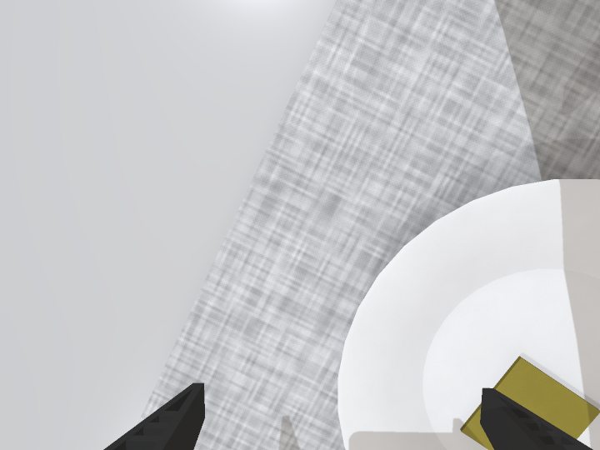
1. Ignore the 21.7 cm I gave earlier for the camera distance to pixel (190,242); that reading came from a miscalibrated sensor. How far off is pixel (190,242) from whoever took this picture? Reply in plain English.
25.3 cm.
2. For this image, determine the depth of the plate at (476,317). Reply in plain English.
I'd say 24.3 cm.
